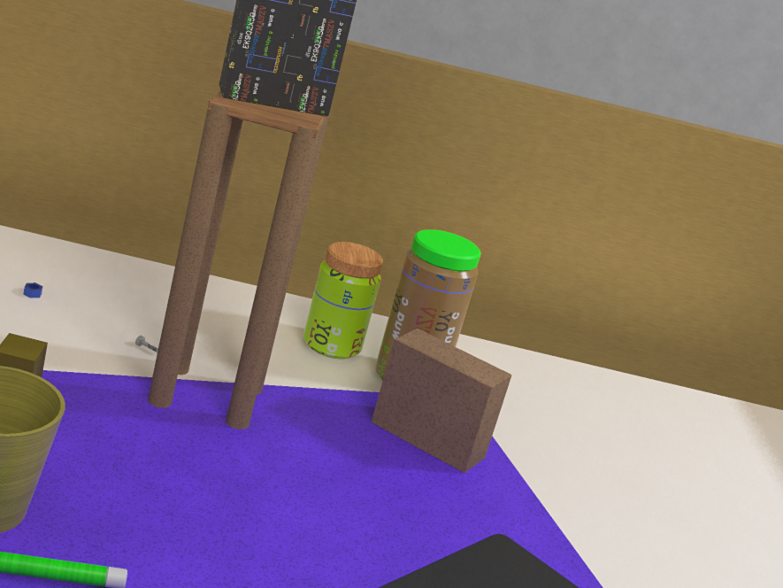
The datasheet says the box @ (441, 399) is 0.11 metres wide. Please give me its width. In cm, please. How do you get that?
Physical size = 11.0 cm (from the question)
No estimate is needed, so the answer is 11.0 cm.
